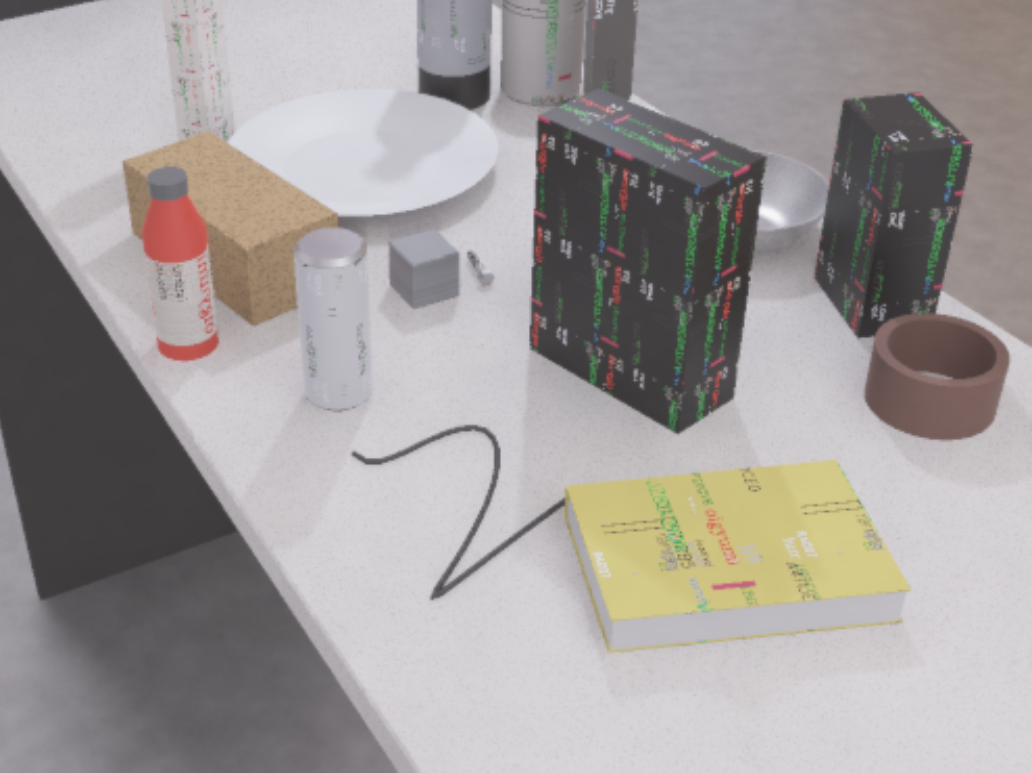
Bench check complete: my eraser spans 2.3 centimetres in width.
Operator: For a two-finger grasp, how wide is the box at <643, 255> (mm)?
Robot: 162
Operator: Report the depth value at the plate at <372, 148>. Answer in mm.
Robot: 1464
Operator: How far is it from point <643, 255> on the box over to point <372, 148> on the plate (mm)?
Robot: 485
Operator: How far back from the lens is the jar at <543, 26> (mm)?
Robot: 1480
